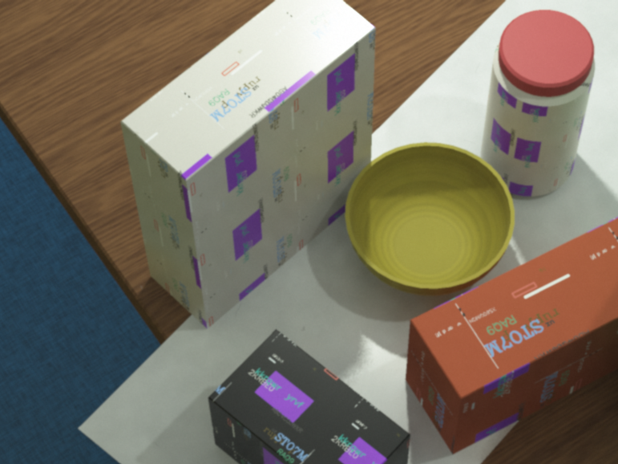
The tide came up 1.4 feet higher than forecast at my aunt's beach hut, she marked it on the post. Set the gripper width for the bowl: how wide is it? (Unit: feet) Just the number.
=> 0.4
